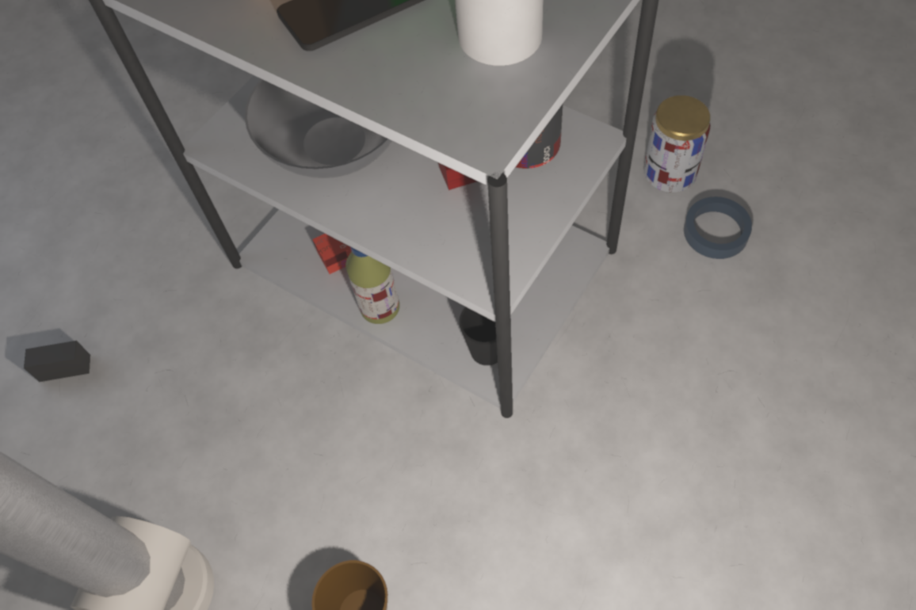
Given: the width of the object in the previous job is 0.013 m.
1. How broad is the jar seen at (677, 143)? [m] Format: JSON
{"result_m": 0.082}
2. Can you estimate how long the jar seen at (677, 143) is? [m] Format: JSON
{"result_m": 0.15}
